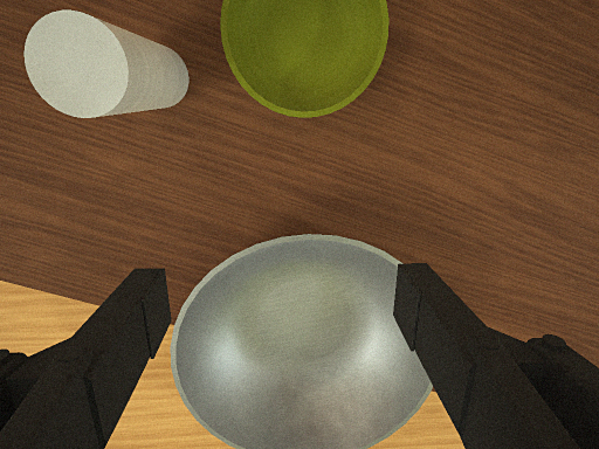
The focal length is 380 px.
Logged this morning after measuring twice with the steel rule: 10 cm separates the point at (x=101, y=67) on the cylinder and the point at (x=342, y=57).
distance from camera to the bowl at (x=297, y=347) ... 21.2 cm
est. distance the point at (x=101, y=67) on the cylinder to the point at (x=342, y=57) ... 10 cm
